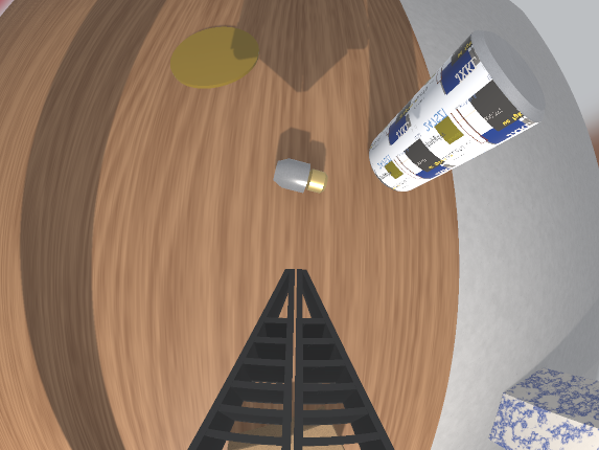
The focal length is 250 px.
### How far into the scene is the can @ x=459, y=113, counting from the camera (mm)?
Around 94 millimeters

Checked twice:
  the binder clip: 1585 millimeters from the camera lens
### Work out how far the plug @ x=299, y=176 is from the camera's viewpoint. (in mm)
Around 163 millimeters

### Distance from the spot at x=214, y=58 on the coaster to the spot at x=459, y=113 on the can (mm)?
Around 205 millimeters

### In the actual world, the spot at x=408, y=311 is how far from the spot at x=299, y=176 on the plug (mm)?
Around 136 millimeters

